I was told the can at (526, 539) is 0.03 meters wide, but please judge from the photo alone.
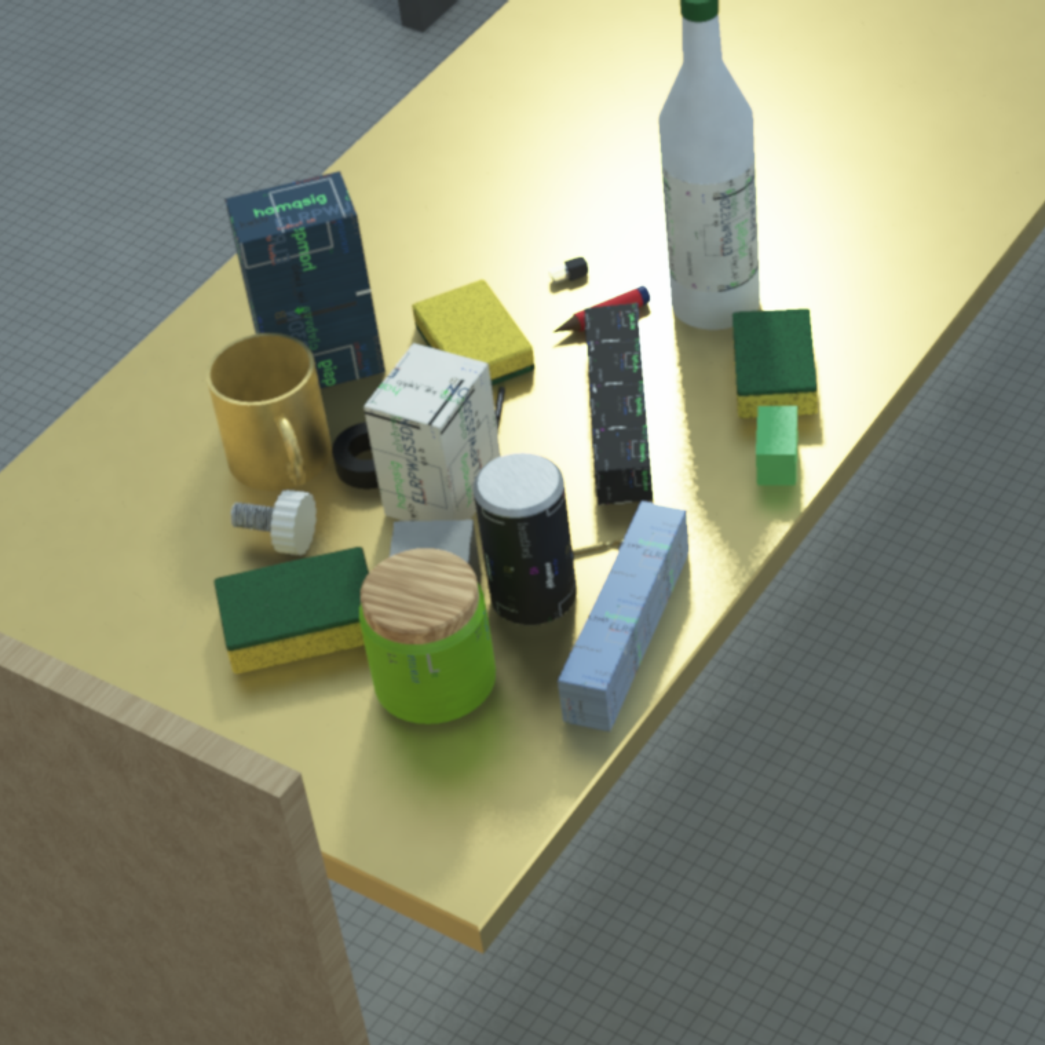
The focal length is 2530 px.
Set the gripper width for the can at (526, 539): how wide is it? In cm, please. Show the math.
Distance: about 182.1 cm
Endpoints: (482, 545), (571, 532)
Apparent size = sqrt((571 - 482)^2 + (545 - 532)^2) = 90 px
Physical size = distance * apparent size / focal length = 182.1 * 90 / 2530 = 6.5 cm
